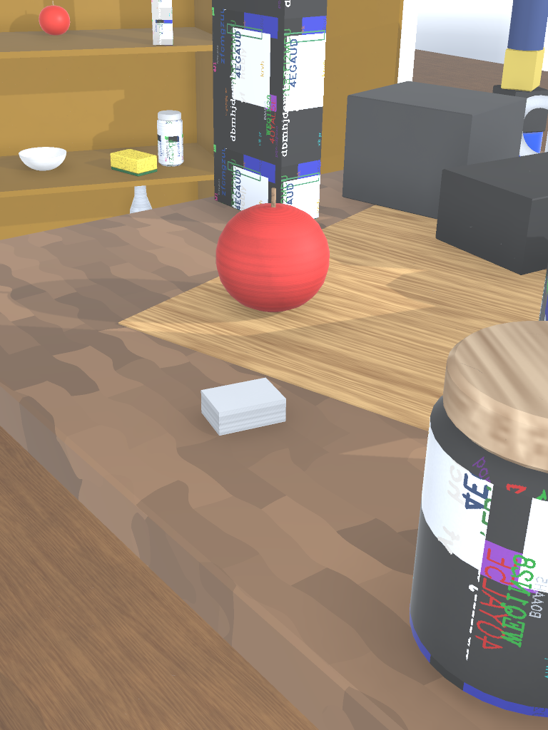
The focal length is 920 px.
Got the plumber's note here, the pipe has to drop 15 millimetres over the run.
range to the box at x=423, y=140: 659 millimetres
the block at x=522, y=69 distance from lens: 789 millimetres
